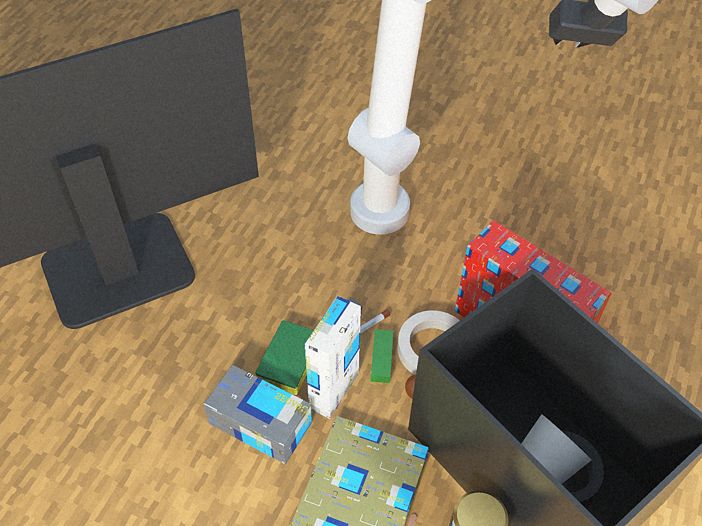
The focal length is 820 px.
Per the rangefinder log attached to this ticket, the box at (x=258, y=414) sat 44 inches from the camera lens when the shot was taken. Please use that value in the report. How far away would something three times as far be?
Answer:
132 inches
